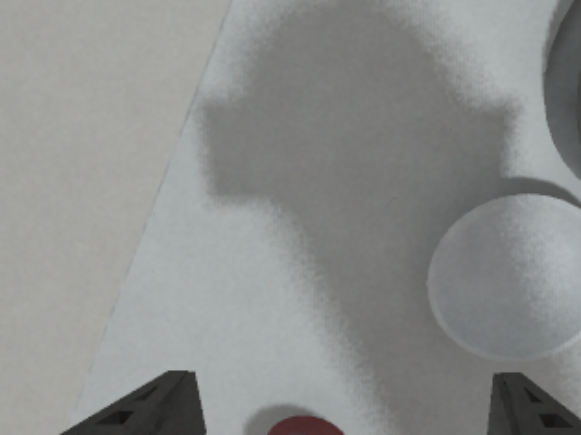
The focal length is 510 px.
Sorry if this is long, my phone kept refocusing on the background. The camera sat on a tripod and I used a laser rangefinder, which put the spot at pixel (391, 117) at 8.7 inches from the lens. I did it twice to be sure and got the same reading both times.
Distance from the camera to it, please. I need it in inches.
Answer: 8.7
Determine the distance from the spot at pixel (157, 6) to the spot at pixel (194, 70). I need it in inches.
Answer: 5.4
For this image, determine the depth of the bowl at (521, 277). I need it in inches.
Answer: 8.7
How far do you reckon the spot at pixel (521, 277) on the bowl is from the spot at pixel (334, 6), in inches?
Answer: 5.5
